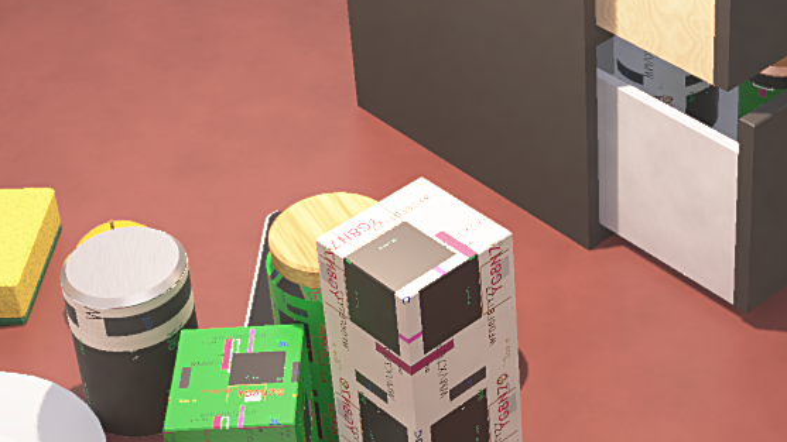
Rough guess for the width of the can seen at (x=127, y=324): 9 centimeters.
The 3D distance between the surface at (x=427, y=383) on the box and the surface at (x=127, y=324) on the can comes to 23 centimeters.
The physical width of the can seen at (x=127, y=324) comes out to 7 centimeters.
